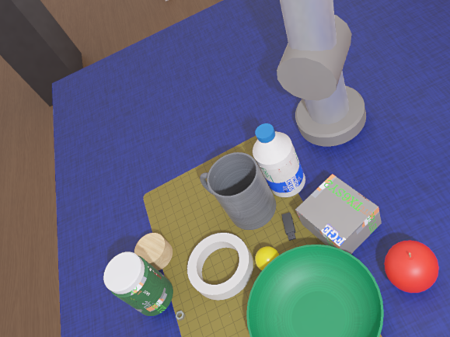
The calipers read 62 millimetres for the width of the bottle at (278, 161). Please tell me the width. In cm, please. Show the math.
True size: about 6.2 cm (your figure)
So the width is 6.2 cm.
